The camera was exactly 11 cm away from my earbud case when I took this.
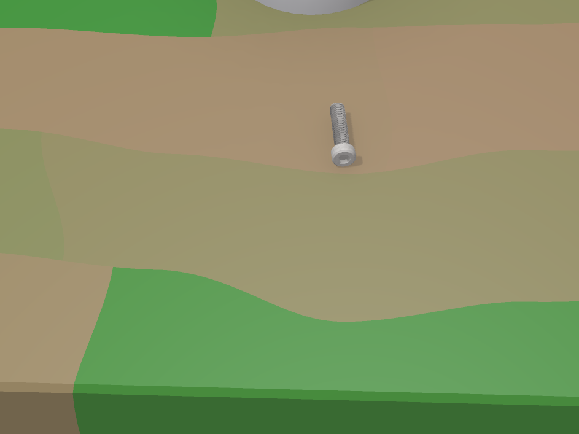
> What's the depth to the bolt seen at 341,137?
70 cm
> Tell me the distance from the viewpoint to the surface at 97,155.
70.6 cm
